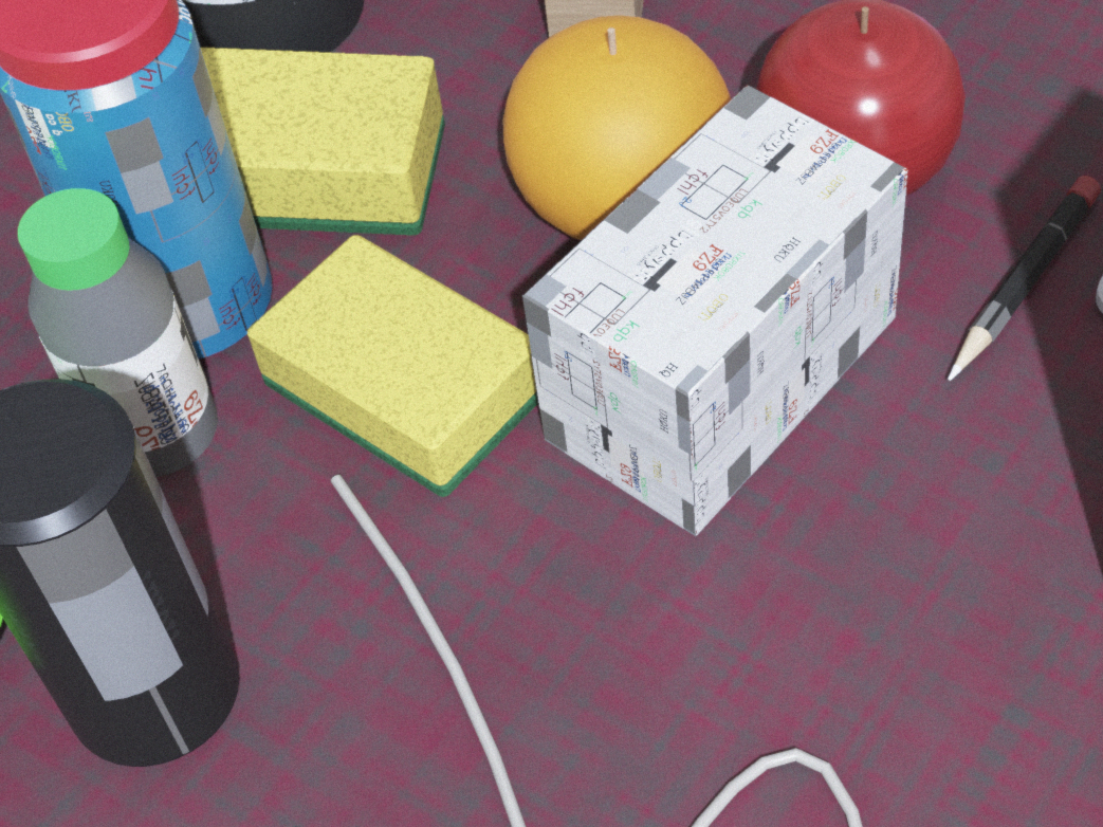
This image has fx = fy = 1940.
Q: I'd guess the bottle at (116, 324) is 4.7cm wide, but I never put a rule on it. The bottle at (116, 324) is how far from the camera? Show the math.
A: True size ~ 4.3 cm
Endpoints: (50, 361), (175, 303)
Size in the image = sqrt((175 - 50)**2 + (361 - 303)**2) = 138 px
Depth = focal length * true size / size in the image = 1940 * 4.3 / 138 = 60.4 cm
